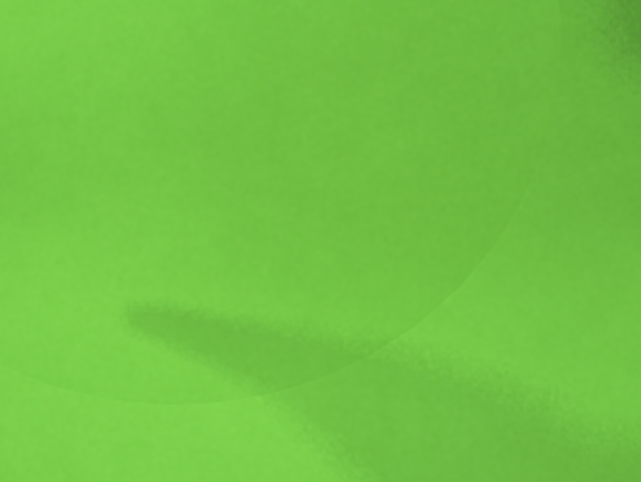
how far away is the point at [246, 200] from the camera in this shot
134 mm
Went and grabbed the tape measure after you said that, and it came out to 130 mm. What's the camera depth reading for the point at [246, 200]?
130 mm
